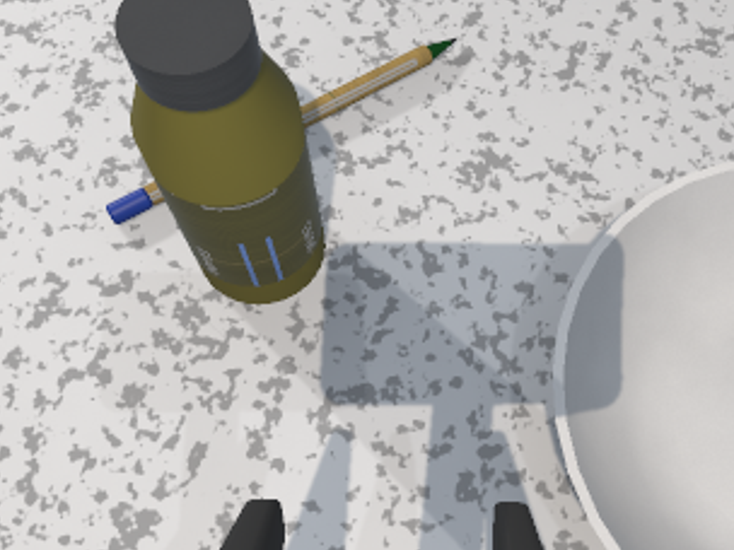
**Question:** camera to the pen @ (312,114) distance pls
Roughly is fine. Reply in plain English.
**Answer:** The distance between the lens and the pen @ (312,114) is 30 centimetres.

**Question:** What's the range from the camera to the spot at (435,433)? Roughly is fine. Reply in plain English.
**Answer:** Relative to the camera, the spot at (435,433) sits at a depth of 26 centimetres.

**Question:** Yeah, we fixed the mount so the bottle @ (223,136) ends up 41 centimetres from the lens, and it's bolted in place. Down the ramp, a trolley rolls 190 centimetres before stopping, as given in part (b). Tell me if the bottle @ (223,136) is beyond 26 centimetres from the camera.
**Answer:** Yep

